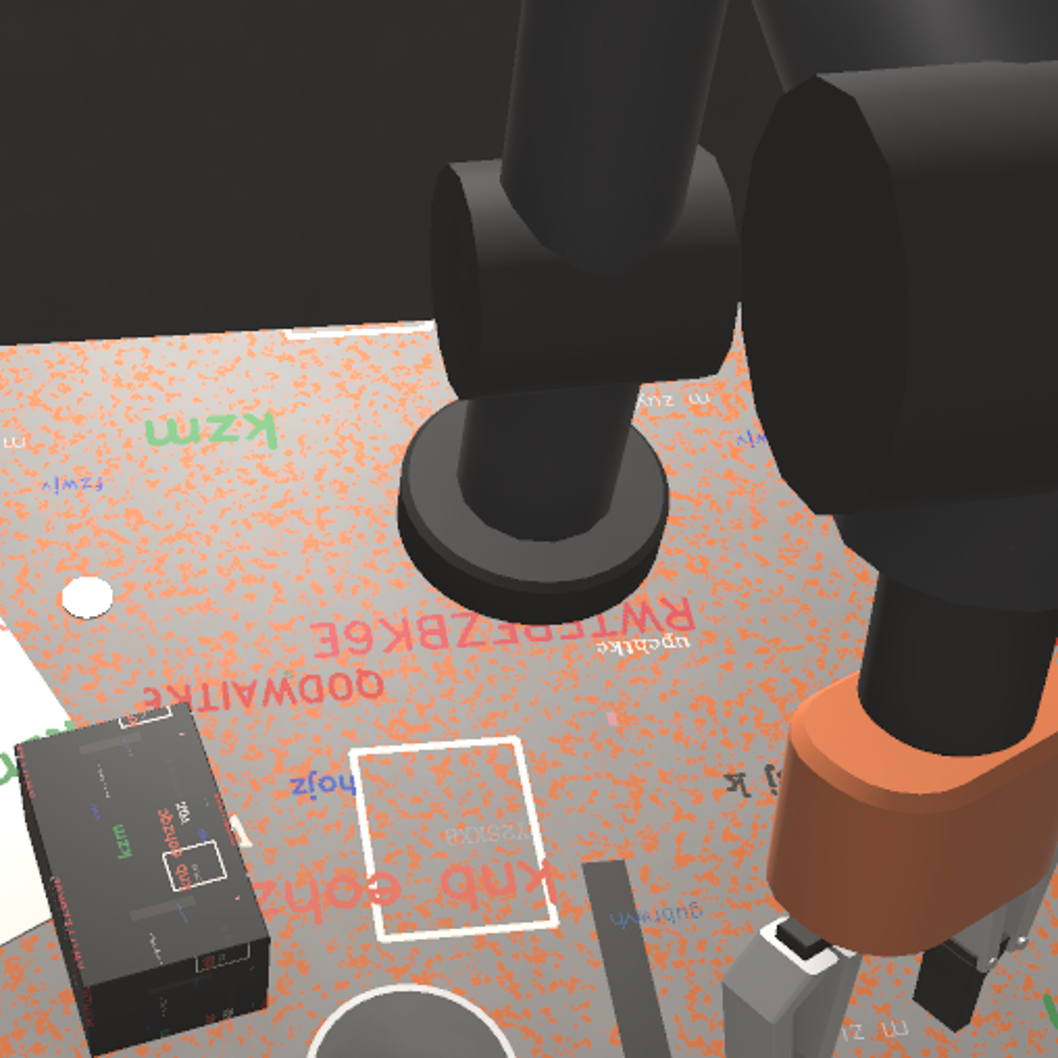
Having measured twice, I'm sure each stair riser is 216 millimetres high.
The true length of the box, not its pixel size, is 136 millimetres.
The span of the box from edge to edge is 82 millimetres.
